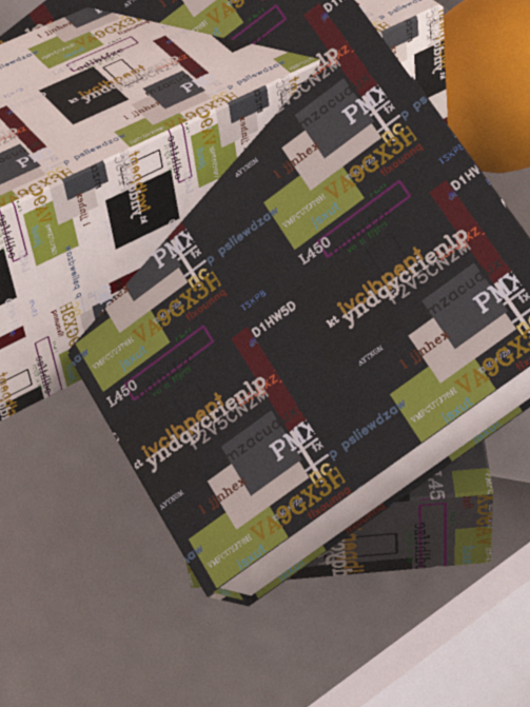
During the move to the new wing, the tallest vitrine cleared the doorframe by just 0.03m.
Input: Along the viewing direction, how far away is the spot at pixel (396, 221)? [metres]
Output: Approximately 0.49m.
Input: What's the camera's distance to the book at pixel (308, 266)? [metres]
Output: Approximately 0.5m.
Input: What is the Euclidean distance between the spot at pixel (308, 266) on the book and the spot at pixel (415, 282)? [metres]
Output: Approximately 0.03m.
